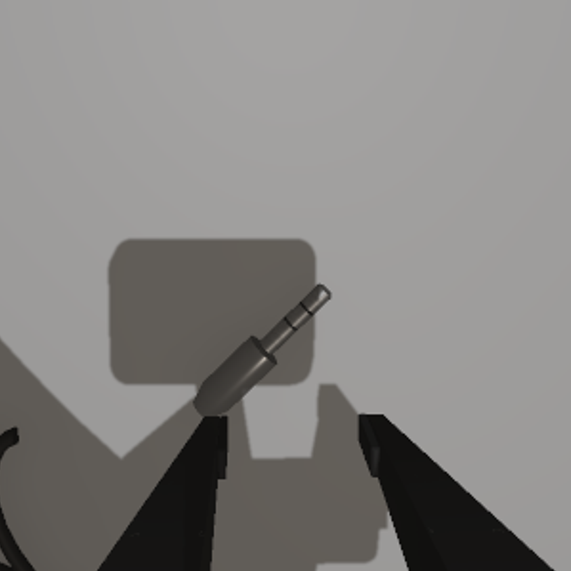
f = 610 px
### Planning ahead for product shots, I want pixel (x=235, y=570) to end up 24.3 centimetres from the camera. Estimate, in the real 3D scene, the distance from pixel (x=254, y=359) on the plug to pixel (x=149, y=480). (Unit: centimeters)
6.4 cm.

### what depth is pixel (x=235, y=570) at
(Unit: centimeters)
23.9 cm.

